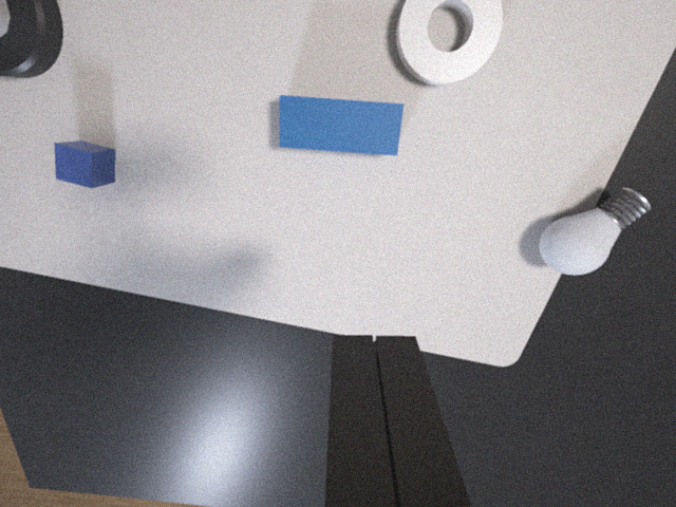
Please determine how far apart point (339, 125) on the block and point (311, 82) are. It comes to 5 cm.
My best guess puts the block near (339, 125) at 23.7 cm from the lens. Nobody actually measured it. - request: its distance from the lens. 25.6 cm.
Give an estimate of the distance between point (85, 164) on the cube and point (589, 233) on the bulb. About 40.4 cm.
